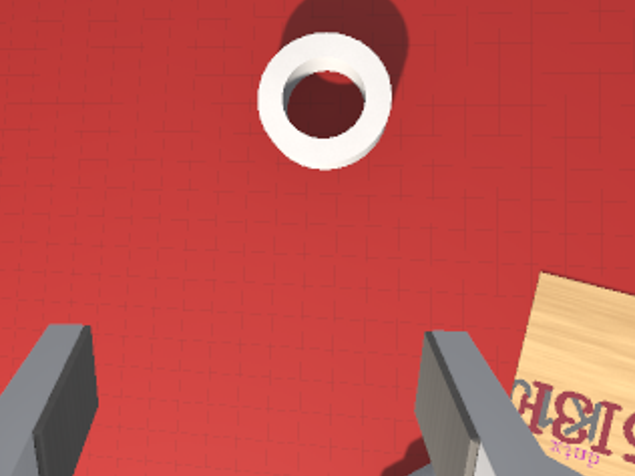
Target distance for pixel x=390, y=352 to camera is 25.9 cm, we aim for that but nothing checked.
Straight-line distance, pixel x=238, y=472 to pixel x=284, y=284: 7.8 cm.
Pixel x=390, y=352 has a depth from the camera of 24.9 cm.
